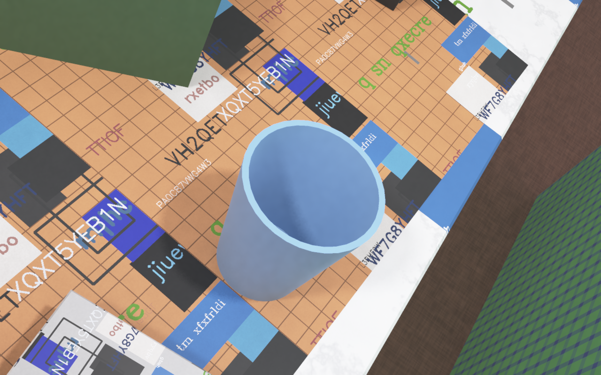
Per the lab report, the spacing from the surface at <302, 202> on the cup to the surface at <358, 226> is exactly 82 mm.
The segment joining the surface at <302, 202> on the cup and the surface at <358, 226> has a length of 82 mm.
